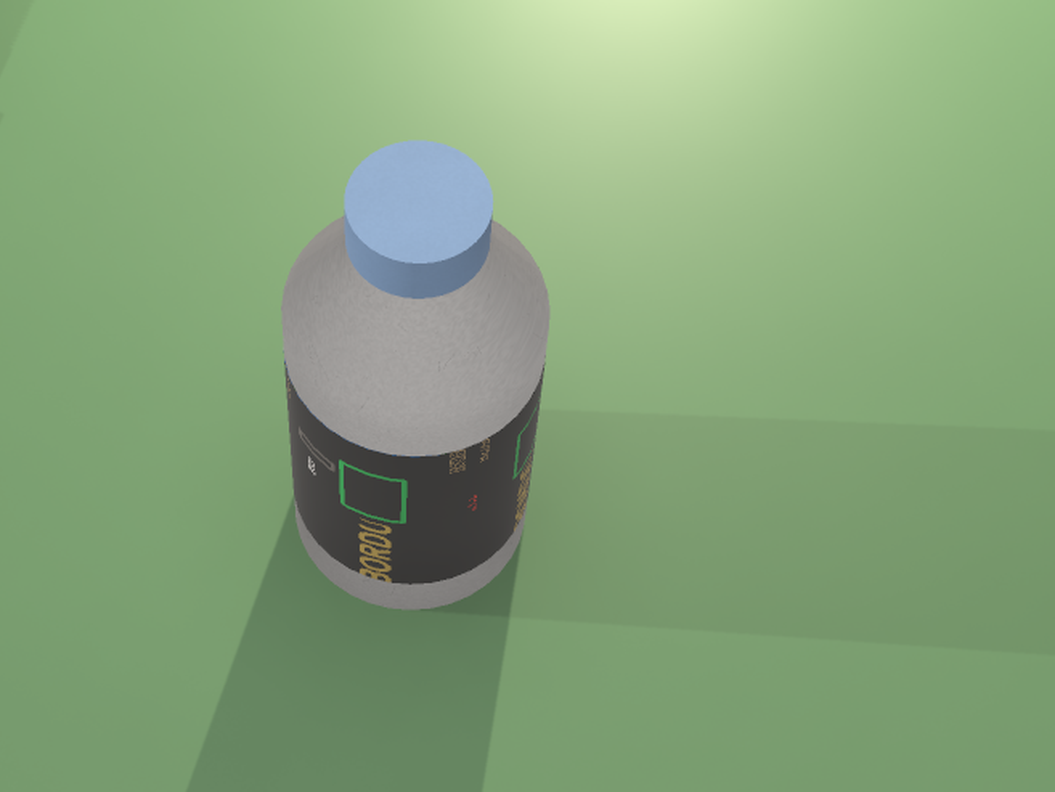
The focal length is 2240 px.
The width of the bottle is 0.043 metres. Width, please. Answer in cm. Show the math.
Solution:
Physical span ≈ 4.3 cm (your figure)
Answer: 4.3 cm
